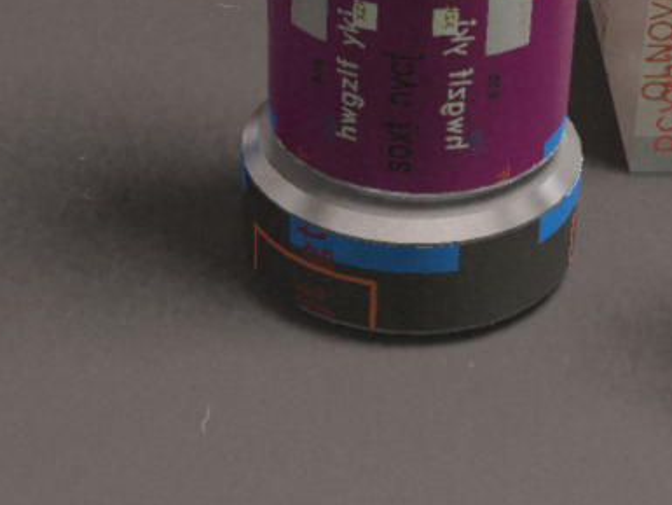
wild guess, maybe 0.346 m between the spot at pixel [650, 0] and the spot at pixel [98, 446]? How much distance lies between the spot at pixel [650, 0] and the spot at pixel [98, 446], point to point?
0.184 m

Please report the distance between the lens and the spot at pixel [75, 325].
0.52 m

